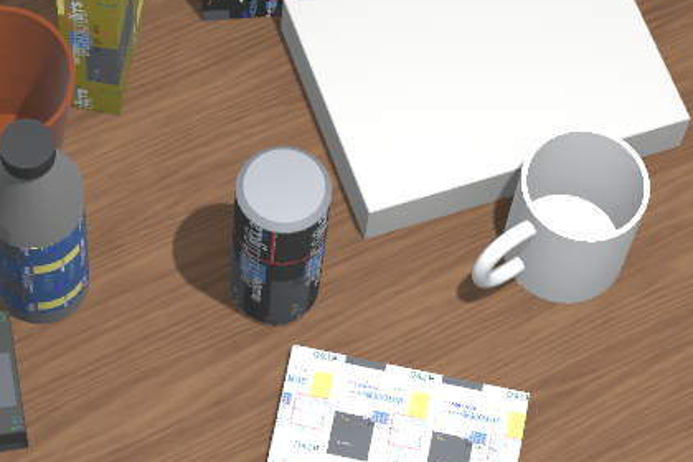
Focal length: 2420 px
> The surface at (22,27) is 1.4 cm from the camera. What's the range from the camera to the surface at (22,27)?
I think there's been a mix-up: it looks like 1.4 metres, not 1.4 cm.
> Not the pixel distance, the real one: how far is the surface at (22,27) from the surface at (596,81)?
0.35 metres
